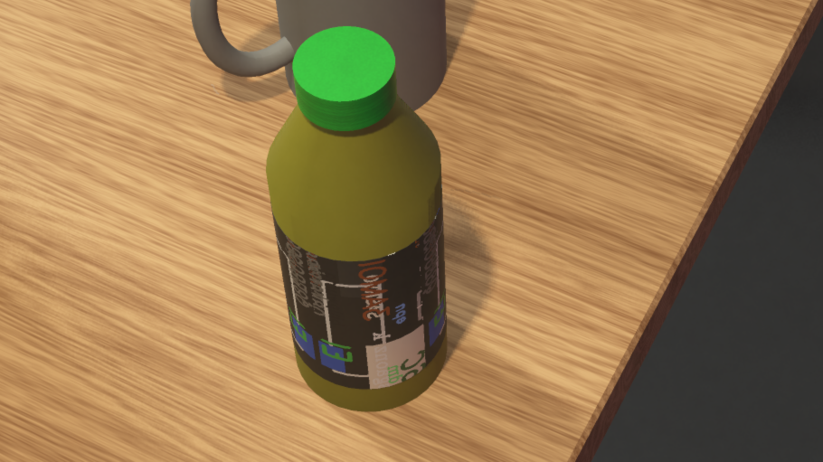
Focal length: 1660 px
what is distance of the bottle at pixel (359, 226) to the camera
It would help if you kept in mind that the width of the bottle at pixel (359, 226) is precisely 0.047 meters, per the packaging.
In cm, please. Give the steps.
Actual size ≈ 4.7 cm (as stated)
Edge pixels: (274, 222), (442, 215)
Size in pixels = √((442 − 274)² + (222 − 215)²) = 168 px
Depth = focal length × actual size ÷ size in pixels = 1660 × 4.7 ÷ 168 = 46.4 cm
